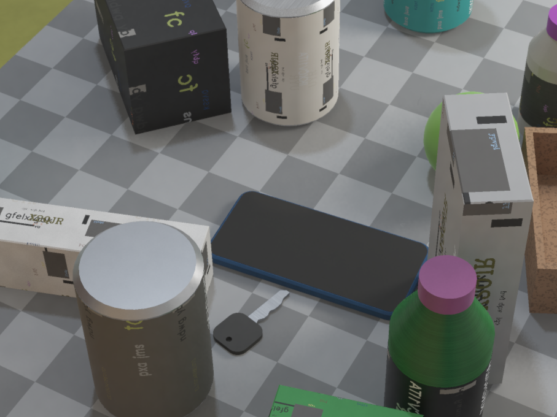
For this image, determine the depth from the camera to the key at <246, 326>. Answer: About 838 millimetres.
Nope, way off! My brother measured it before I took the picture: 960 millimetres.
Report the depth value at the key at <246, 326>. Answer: 960 millimetres.
